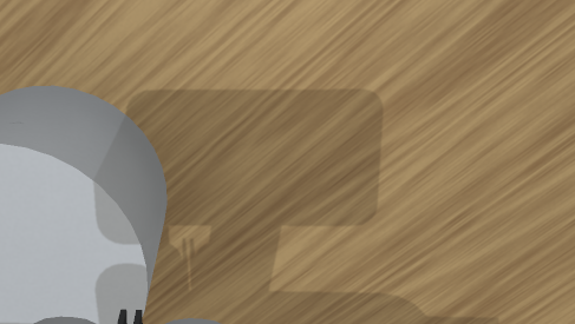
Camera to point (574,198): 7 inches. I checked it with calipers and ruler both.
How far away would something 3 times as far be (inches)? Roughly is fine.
21
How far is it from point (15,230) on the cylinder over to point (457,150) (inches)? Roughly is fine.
4
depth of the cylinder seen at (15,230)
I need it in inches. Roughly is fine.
5
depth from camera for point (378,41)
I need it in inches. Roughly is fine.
6
